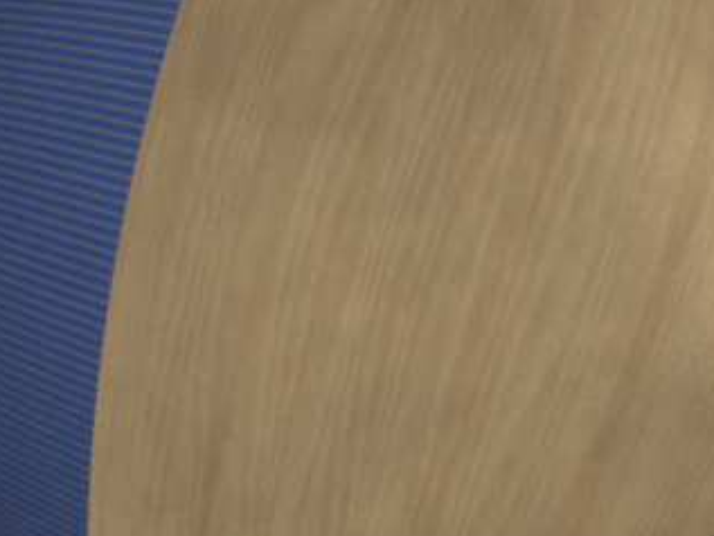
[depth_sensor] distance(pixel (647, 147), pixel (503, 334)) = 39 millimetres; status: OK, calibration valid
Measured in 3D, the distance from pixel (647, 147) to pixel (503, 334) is 39 millimetres.
